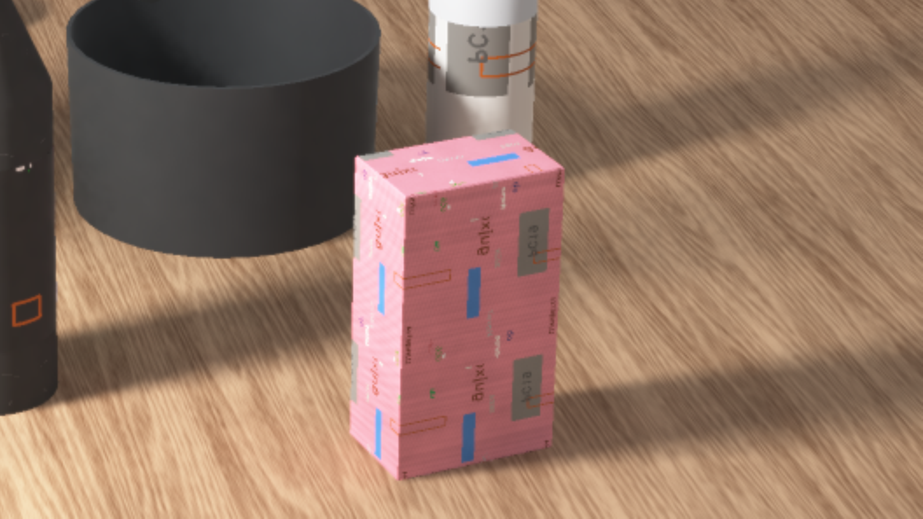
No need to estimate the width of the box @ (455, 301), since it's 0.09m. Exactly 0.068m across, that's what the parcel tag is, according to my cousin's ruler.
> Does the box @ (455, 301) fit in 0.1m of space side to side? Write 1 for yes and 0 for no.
1
